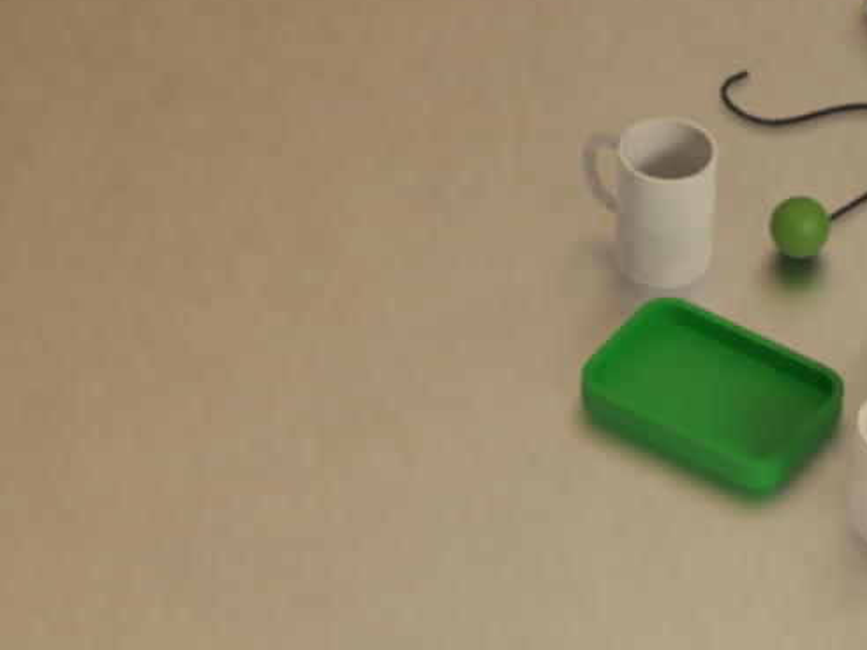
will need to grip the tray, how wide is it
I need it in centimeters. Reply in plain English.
That'd be about 17 cm.
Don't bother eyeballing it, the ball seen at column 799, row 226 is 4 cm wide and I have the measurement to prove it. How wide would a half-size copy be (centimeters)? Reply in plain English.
It works out to 2 cm.
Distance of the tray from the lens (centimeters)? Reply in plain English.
The camera is 354 cm from the tray.
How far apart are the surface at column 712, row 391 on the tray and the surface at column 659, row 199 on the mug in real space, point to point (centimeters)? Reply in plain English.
It comes to 14 cm.
